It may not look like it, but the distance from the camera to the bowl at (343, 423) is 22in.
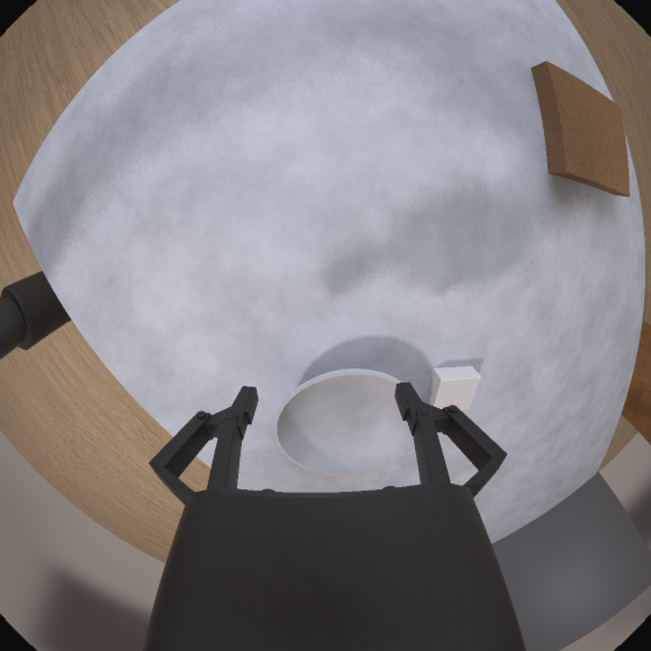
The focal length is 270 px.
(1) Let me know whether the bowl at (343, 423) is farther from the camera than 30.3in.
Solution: No.
